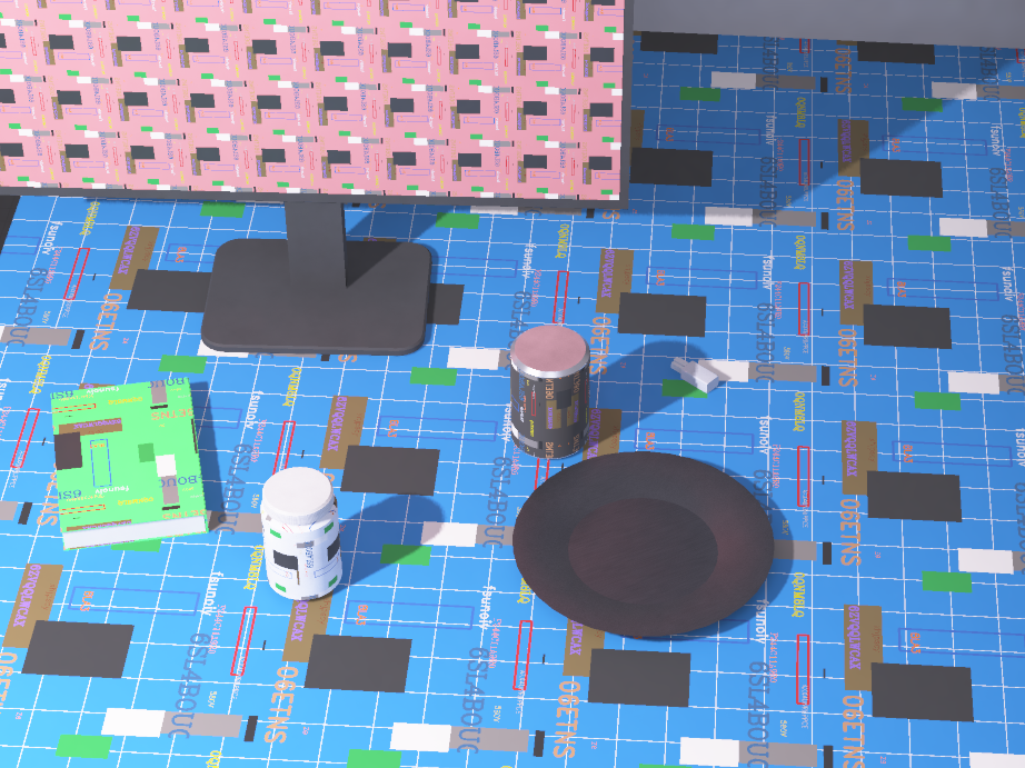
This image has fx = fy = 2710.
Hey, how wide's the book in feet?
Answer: 0.4 feet
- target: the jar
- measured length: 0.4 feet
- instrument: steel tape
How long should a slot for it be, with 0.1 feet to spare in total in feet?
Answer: 0.5 feet
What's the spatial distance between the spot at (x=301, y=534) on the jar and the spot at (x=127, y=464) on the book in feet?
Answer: 0.8 feet
